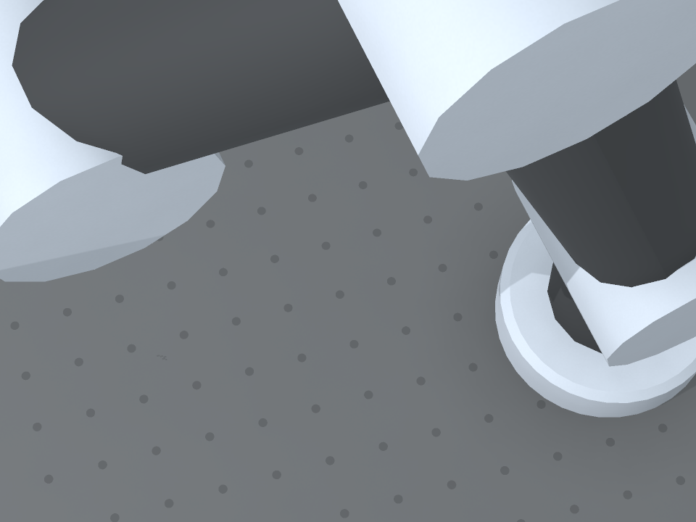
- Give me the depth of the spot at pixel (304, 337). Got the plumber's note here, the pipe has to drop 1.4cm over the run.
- 81.4cm
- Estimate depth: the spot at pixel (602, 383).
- 77.1cm
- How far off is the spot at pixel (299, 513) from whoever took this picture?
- 78.7cm
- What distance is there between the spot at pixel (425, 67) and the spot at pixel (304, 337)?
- 45.7cm
